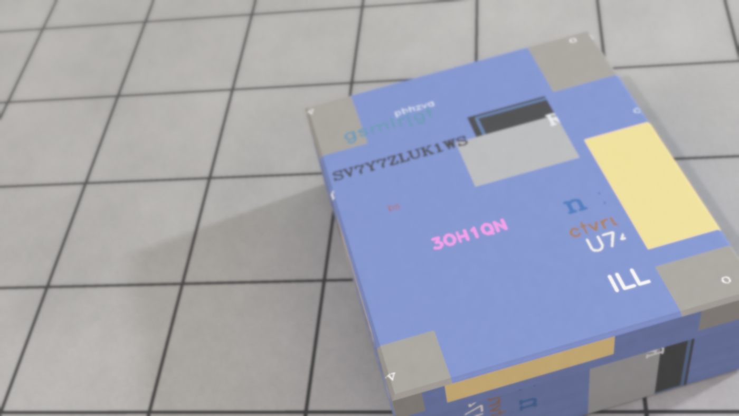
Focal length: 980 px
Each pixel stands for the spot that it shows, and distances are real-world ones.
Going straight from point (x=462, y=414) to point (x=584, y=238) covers 0.044 meters.
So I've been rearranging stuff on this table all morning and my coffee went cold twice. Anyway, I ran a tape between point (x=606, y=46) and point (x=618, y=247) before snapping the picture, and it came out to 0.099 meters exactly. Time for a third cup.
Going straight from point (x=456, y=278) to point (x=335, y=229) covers 0.057 meters.
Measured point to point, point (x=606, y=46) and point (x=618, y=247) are 0.099 meters apart.
